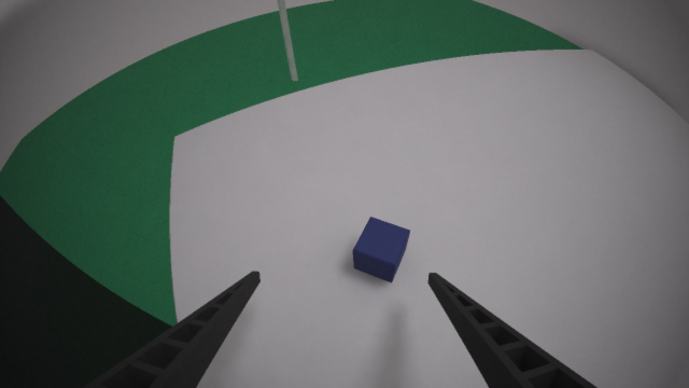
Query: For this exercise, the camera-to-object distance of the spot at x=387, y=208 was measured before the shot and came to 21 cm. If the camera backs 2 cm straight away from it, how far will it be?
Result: That comes to 23 cm.
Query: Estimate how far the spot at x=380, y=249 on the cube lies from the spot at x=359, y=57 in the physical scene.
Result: 204.9 cm
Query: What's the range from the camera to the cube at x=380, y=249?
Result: That's 15.7 cm.
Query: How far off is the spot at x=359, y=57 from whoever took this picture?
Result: It's 190.7 cm away.
